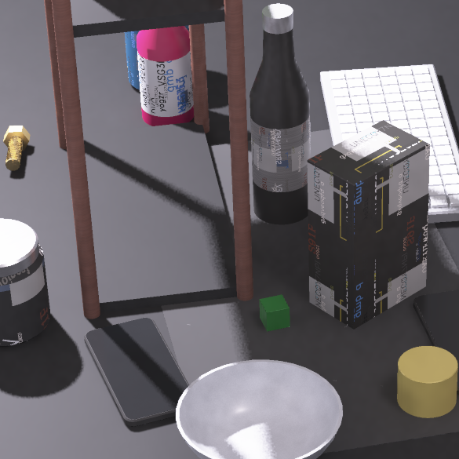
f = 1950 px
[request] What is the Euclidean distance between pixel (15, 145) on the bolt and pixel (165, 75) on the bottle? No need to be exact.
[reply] 0.2 m
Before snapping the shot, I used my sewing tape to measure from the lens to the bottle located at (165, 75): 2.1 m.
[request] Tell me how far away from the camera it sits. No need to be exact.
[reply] 2.1 m
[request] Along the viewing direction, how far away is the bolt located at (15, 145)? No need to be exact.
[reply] 2.1 m
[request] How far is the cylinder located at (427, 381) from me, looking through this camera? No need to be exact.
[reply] 1.7 m
